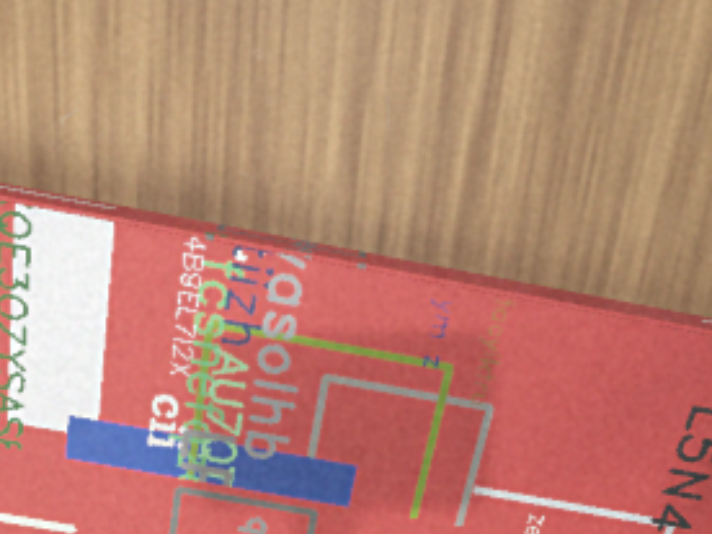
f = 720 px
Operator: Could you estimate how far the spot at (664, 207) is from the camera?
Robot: 168 millimeters
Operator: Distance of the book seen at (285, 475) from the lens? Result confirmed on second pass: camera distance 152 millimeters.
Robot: 152 millimeters
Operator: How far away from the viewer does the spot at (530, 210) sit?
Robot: 158 millimeters
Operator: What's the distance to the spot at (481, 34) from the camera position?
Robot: 152 millimeters
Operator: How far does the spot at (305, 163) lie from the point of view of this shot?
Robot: 157 millimeters
